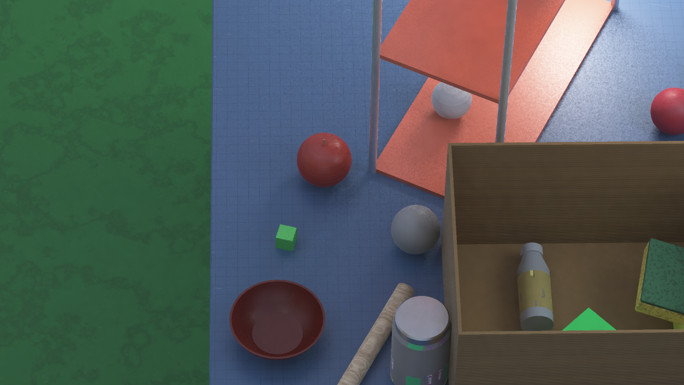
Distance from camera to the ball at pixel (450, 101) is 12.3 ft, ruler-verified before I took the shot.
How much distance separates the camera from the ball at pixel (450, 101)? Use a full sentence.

The depth of the ball at pixel (450, 101) is 12.3 ft.

